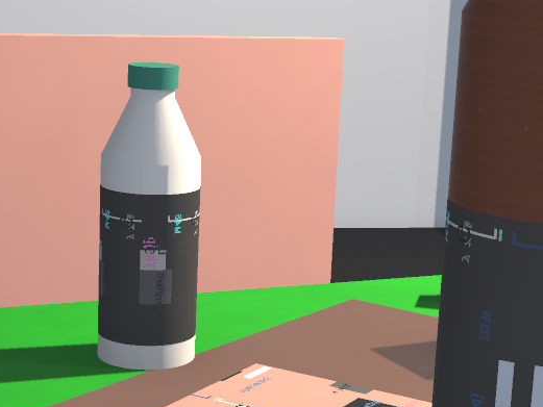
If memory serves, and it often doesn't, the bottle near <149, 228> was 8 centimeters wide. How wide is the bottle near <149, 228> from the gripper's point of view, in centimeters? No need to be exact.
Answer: 6
